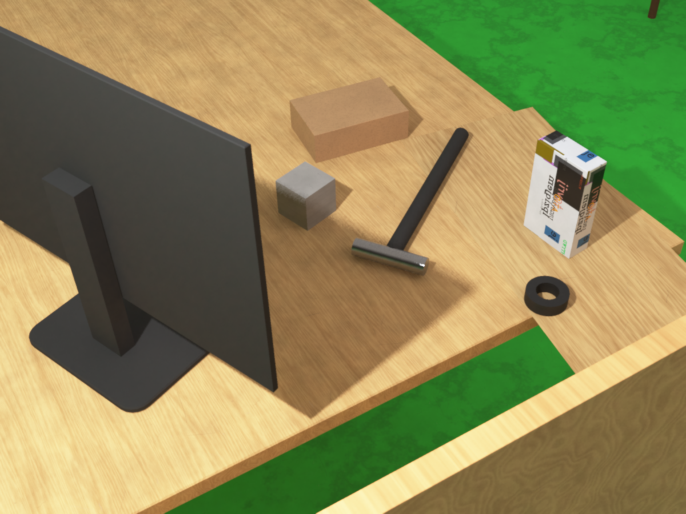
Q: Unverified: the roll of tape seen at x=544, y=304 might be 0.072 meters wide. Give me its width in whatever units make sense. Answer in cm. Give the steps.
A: Depth ≈ 120.7 cm
Edge pixels: (524, 291), (568, 300)
Apparent size = √((568 - 524)² + (300 - 291)²) = 45 px
Focal length ≈ 890 px
Physical size = depth × apparent size / focal length = 120.7 × 45 / 890 = 6.1 cm
